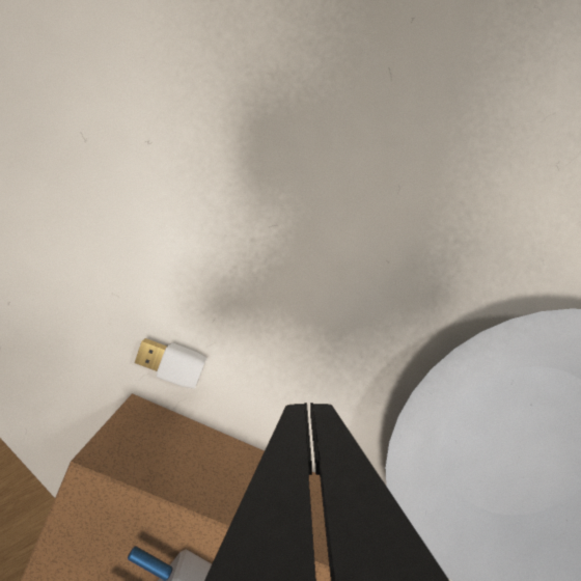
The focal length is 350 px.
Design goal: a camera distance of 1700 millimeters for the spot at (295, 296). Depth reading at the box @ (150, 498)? Maybe 129 millimeters.
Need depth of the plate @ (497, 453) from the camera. About 180 millimeters.
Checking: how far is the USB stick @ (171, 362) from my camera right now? It's about 164 millimeters away.
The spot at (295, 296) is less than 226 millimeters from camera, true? yes
